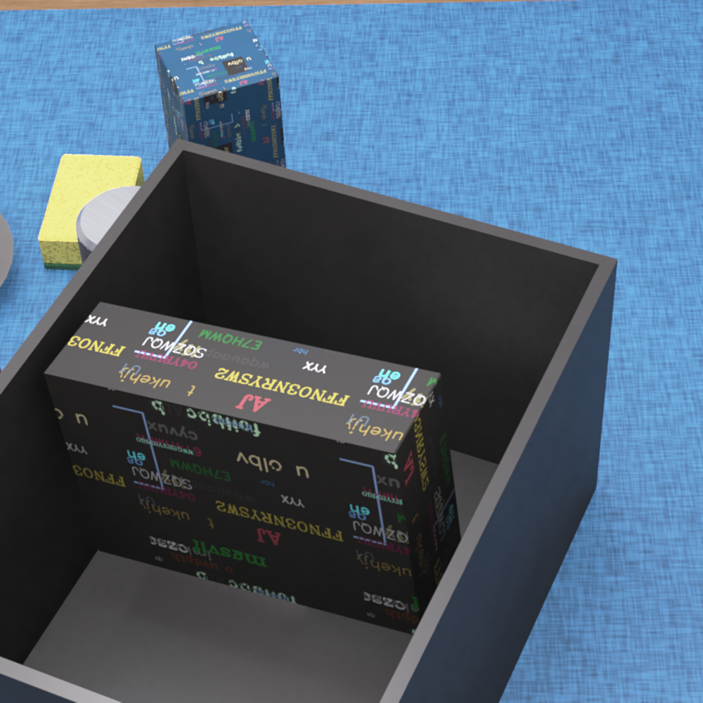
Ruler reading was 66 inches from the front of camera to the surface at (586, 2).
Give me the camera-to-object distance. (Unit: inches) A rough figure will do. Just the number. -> 66
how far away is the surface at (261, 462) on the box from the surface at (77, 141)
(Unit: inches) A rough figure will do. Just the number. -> 23
